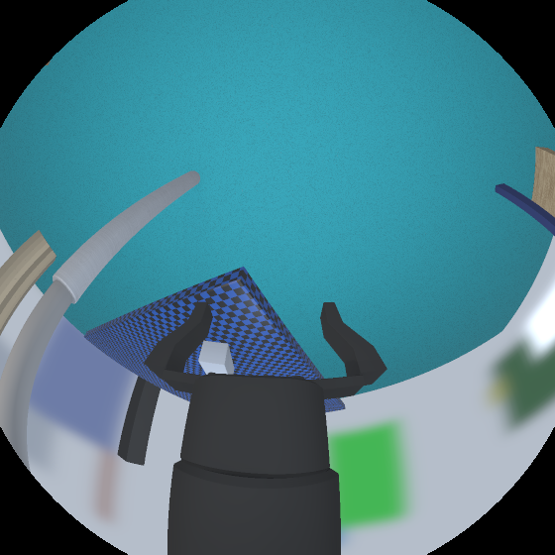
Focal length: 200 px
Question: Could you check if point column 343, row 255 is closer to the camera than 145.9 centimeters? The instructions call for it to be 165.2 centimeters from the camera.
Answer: yes

